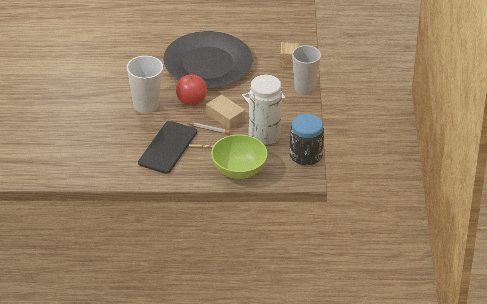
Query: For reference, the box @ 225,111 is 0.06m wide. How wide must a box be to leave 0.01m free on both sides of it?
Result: 0.08m
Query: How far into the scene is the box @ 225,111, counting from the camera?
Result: 4.29m
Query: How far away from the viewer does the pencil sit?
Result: 4.28m
